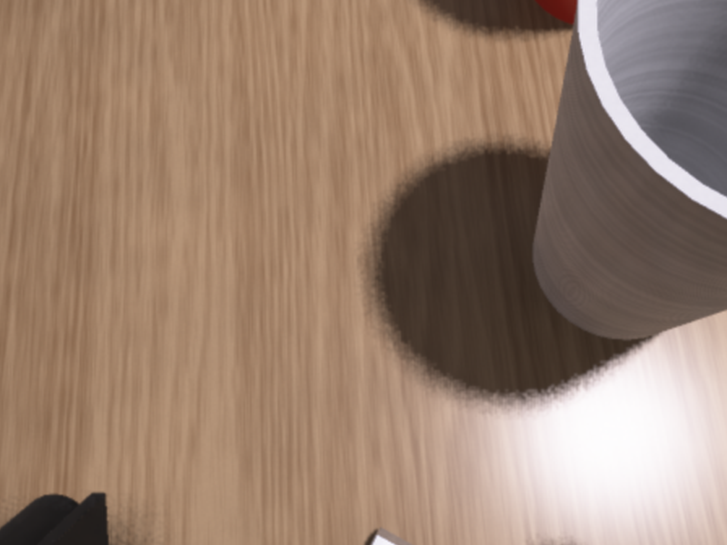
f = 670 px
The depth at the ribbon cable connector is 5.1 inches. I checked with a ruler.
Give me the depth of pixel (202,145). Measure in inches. roughly 8.9 inches
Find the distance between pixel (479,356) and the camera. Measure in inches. roughly 7.8 inches
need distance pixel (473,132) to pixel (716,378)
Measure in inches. roughly 4.3 inches
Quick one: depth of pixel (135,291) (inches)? roughly 8.3 inches
